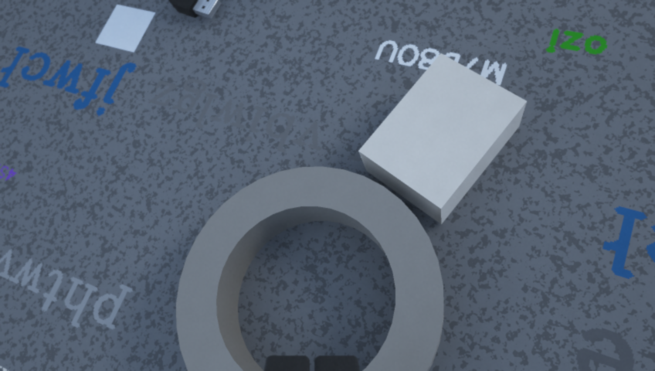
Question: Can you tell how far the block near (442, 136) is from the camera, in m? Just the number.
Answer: 0.214

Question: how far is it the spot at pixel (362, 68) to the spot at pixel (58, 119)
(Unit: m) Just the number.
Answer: 0.184

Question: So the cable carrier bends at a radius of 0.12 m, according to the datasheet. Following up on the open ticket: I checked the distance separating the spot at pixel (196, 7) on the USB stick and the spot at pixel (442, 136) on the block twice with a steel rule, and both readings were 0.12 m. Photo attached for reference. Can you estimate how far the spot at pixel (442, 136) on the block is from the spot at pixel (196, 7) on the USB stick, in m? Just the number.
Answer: 0.12

